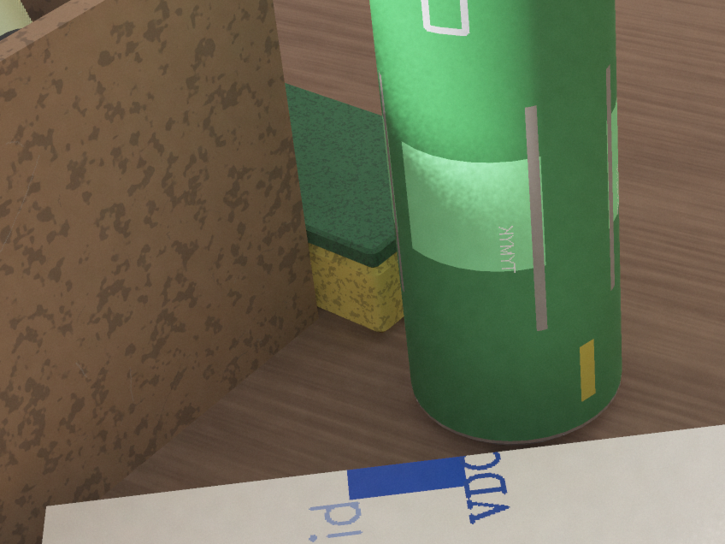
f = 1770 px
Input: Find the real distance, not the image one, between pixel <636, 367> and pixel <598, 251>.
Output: 58 mm.
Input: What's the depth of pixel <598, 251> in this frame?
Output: 405 mm.
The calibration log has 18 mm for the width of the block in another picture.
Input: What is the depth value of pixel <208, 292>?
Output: 441 mm.
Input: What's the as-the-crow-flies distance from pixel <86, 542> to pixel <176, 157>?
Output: 92 mm.
